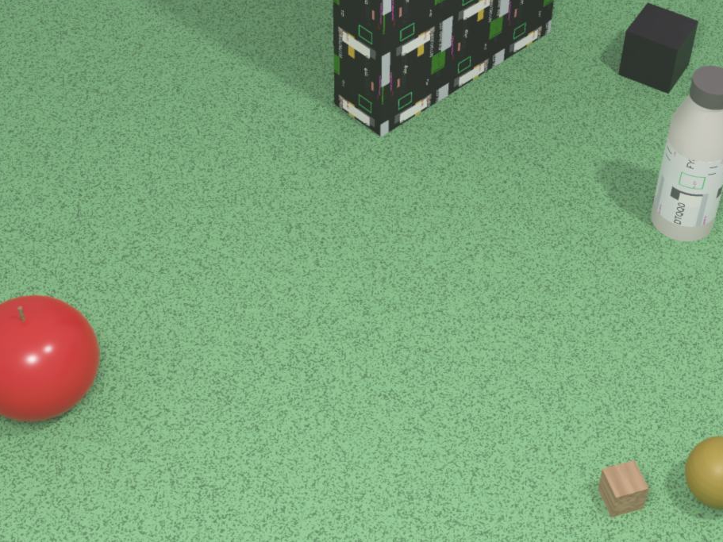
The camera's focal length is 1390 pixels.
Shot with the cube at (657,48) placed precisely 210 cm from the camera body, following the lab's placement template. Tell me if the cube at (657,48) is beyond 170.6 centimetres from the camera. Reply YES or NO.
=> YES
